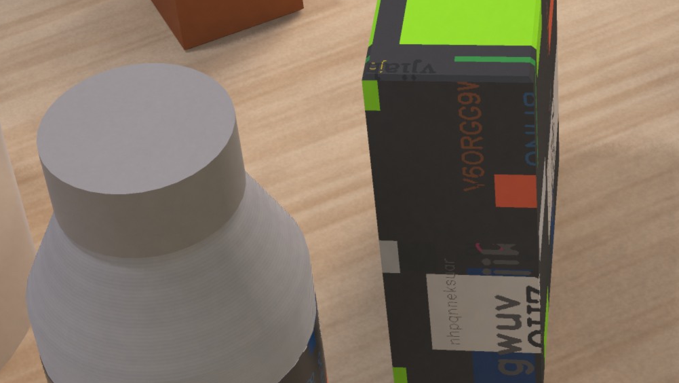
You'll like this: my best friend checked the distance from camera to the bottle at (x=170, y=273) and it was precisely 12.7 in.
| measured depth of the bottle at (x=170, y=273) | 12.7 in |
